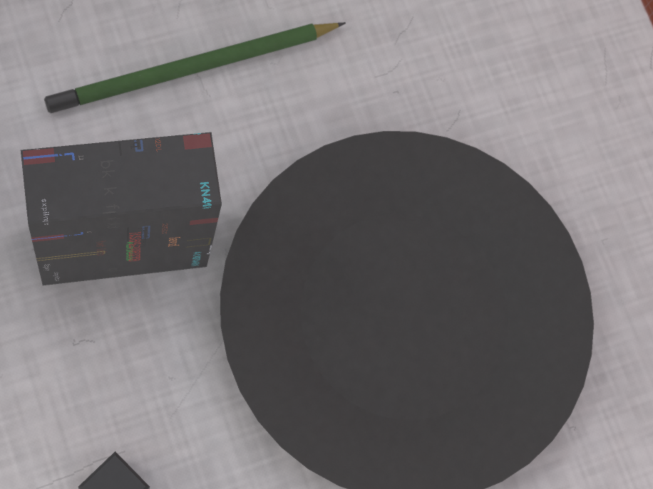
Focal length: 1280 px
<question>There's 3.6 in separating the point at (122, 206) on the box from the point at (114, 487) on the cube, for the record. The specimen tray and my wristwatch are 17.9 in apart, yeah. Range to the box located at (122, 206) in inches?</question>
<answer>The camera is 14.3 in from the box located at (122, 206).</answer>
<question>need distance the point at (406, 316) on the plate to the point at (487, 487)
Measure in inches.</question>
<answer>Straight line: 2.5 in.</answer>
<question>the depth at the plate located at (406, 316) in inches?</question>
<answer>The camera is 17.2 in from the plate located at (406, 316).</answer>
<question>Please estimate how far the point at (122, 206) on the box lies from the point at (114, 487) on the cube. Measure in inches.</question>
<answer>Based on your figure, 3.6 in.</answer>
